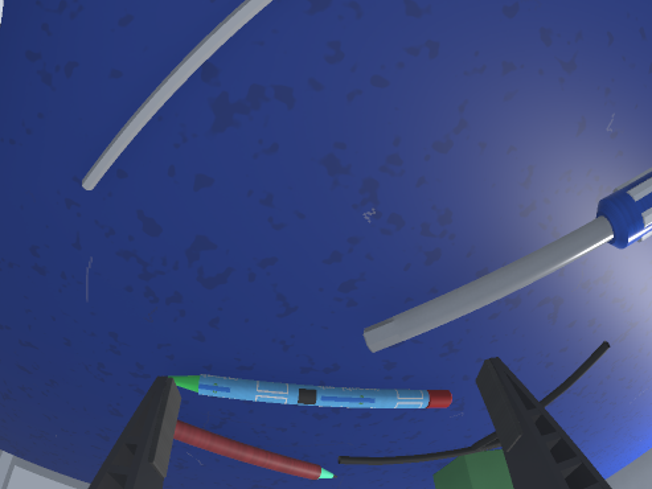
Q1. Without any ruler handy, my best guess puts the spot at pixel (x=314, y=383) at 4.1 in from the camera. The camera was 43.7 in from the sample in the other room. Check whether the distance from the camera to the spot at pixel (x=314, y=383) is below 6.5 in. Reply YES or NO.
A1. YES.

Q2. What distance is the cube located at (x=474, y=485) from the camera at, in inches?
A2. 7.1

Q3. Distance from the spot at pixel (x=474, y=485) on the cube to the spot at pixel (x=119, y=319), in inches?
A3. 8.3

